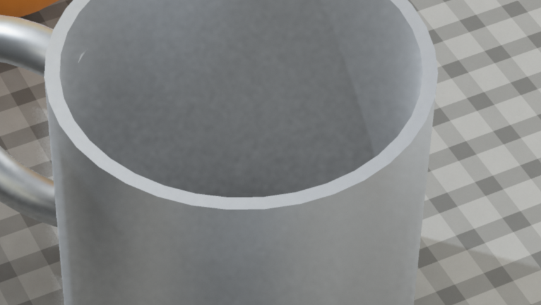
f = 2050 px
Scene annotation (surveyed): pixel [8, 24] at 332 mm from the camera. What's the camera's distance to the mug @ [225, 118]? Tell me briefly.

That's 365 mm.

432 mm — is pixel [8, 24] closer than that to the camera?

Yes.

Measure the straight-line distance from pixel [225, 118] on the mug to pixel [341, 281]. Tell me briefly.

Straight line: 60 mm.

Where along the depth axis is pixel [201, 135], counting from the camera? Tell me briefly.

Depth: 367 mm.

